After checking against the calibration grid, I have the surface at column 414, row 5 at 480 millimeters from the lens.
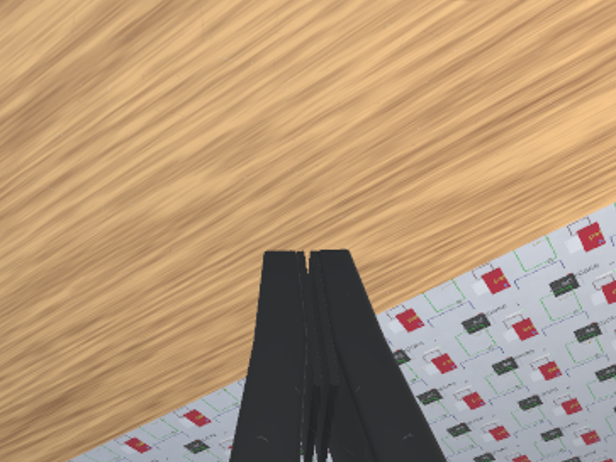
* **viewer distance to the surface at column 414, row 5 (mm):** 480
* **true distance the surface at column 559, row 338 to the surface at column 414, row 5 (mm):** 2287
